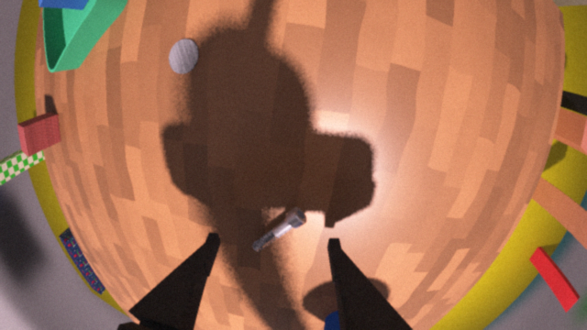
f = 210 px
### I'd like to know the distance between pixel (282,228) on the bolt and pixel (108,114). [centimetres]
16.3

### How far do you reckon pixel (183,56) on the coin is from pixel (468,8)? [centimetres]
18

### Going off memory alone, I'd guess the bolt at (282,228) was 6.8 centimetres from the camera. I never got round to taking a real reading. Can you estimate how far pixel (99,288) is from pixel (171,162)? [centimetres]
281.5

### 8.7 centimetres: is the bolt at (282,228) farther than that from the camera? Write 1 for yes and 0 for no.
1

